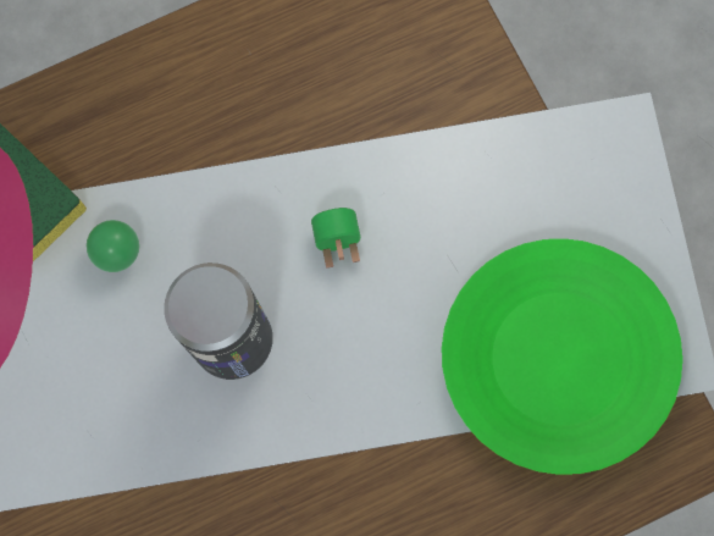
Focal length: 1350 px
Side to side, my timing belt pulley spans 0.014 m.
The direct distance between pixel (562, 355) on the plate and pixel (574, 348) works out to 0.011 m.
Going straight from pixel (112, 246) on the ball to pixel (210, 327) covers 0.151 m.
